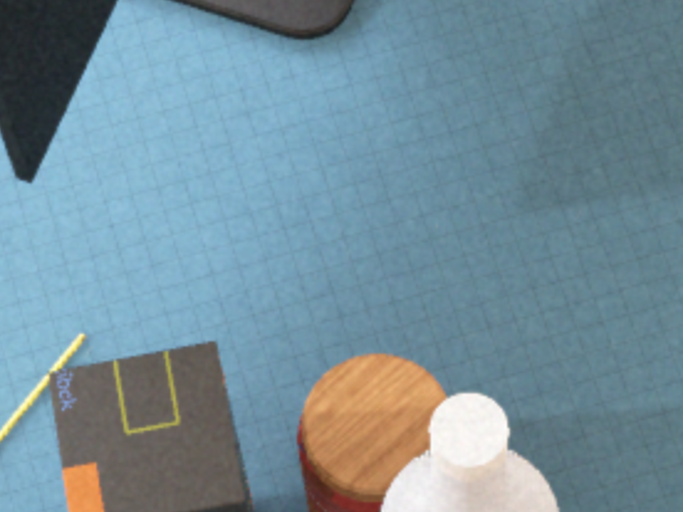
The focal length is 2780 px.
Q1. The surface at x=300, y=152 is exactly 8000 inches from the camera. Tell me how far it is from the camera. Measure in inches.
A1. I think there's been a mix-up: it looks like 57.1 inches, not 8000 inches.

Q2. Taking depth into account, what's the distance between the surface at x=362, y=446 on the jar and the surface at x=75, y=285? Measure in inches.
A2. 9 inches

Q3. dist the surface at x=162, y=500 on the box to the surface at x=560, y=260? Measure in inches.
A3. 13.2 inches

